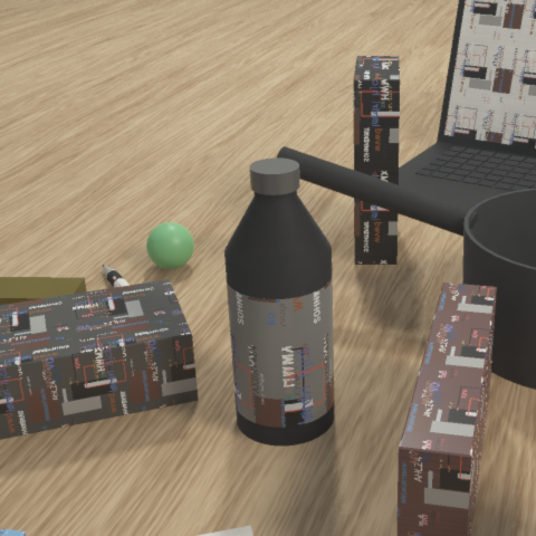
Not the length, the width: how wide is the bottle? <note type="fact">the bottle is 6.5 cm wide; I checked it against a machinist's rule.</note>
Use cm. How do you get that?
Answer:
True size = 6.5 cm (your figure)
There's nothing to calculate: the width is 6.5 cm.
